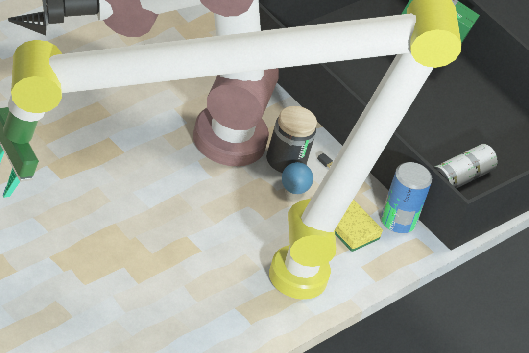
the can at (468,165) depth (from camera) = 4.15 metres
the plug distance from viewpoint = 4.14 metres
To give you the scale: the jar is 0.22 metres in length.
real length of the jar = 0.22 metres
